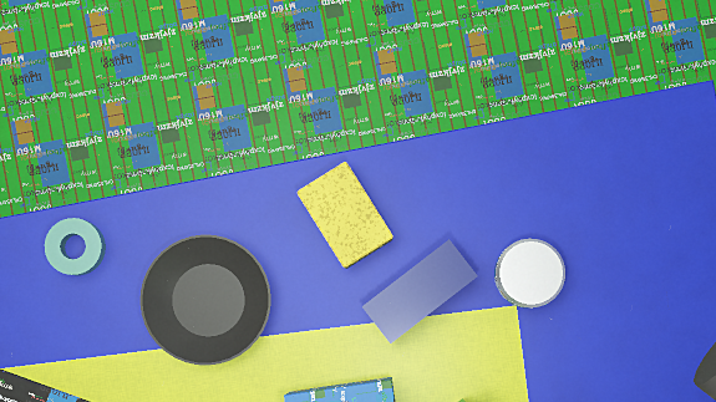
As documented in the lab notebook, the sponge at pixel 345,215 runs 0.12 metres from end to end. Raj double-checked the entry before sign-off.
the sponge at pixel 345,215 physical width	0.08 metres
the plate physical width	0.17 metres
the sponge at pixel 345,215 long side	0.12 metres
